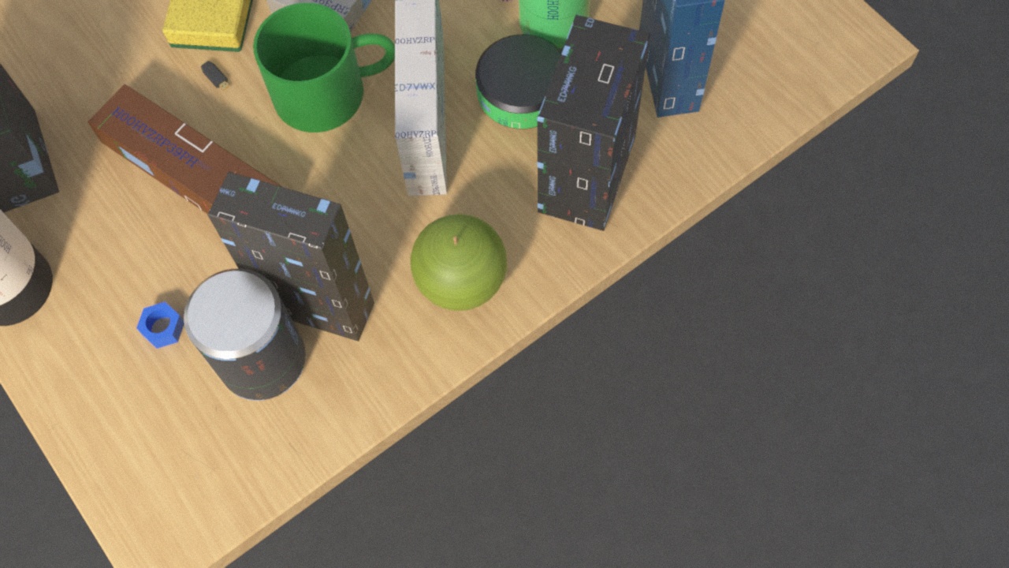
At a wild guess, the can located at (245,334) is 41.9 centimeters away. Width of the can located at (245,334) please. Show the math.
Depth ≈ 87.9 cm
Edges: (204, 357), (288, 312)
Apparent size = √((288 − 204)² + (357 − 312)²) = 95 px
Focal length ≈ 1160 px
Real size = depth × apparent size ÷ focal length = 87.9 × 95 ÷ 1160 = 7.2 cm
